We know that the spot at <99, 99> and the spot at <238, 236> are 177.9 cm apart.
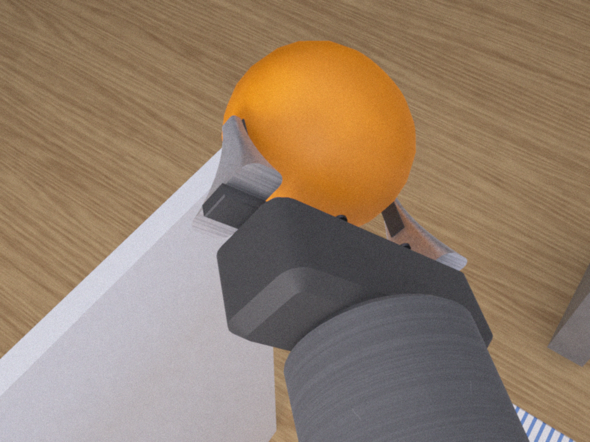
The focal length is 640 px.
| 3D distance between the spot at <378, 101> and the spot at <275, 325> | 11.1 cm |
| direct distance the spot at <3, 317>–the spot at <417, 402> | 146 cm |
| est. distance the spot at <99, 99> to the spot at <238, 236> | 177.9 cm |
